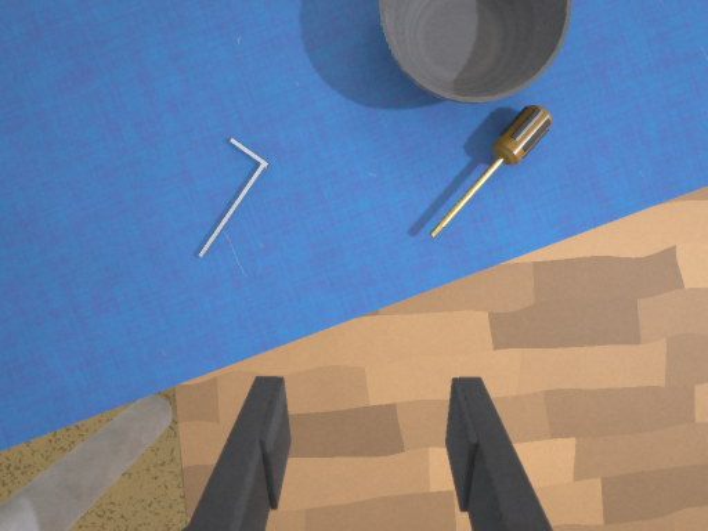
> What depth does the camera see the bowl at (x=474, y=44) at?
around 28.5cm
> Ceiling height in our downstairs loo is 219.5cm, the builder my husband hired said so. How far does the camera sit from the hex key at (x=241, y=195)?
around 28.4cm
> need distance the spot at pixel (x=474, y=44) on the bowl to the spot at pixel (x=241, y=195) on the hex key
around 19.5cm
